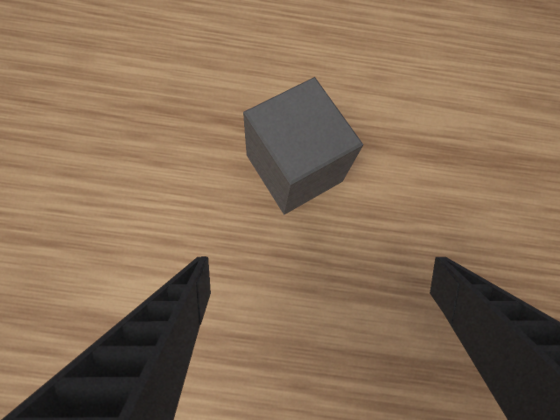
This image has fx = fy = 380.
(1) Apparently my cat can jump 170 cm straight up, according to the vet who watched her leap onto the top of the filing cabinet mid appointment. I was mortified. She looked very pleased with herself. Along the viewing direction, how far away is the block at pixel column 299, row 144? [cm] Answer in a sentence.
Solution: It's 20.2 cm away.
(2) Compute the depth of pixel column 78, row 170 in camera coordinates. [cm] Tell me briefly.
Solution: Maybe 25.2 cm.
